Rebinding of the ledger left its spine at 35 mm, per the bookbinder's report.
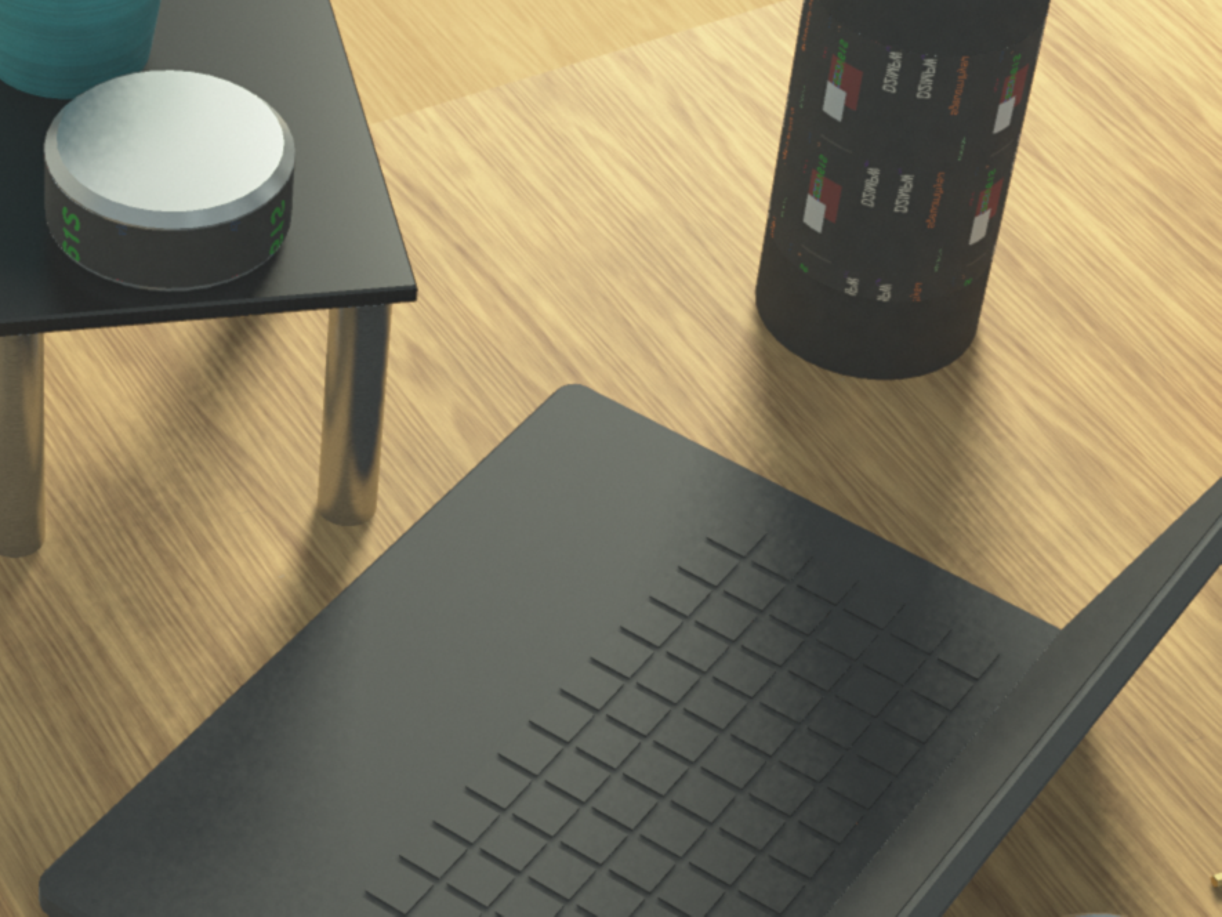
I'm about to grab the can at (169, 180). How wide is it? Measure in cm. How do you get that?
Distance: about 120.0 cm
Edge pixels: (44, 180), (293, 180)
Size in the image = 293 - 44 = 249 px
Focal length: about 3570 px
Actual size = distance * size in the image / focal length = 120.0 * 249 / 3570 = 8.4 cm
